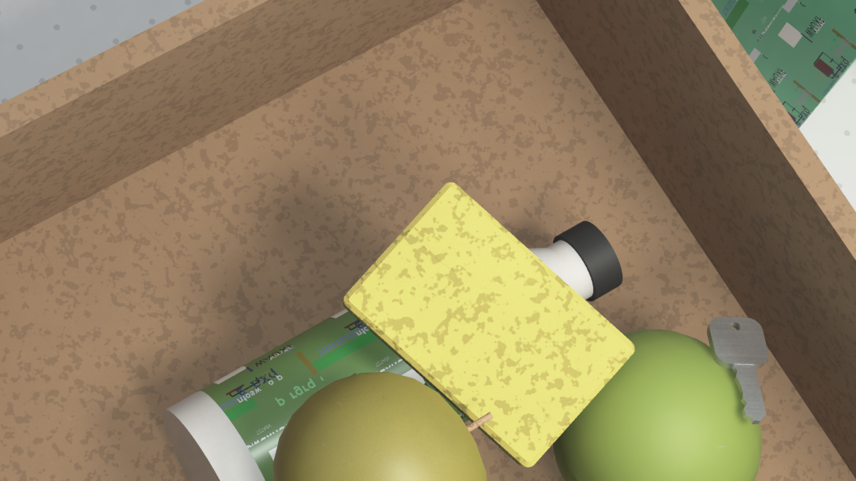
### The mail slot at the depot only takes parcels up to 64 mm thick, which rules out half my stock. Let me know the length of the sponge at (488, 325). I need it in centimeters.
Roughly 9.3 cm

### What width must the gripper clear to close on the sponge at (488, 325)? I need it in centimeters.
Roughly 6.1 cm

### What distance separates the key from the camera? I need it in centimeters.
Roughly 94.3 cm

